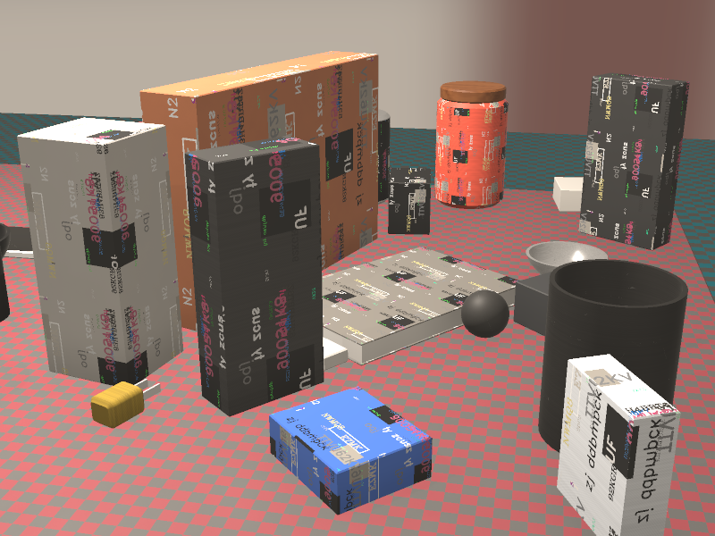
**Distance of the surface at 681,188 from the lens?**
3.996 m

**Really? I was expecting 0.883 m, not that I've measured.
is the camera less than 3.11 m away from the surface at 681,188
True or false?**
false

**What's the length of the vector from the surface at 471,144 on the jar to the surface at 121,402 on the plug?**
0.589 m

